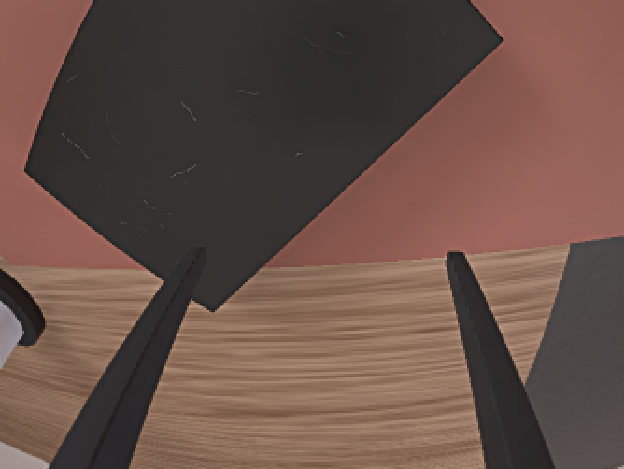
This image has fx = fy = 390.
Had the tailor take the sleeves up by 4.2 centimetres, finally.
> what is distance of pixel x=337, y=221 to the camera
Seen from the camera, pixel x=337, y=221 lies at a depth of 21.5 centimetres.
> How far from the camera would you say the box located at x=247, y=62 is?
The depth at the box located at x=247, y=62 is 14.1 centimetres.
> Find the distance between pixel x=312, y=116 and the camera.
Seen from the camera, pixel x=312, y=116 lies at a depth of 15.2 centimetres.
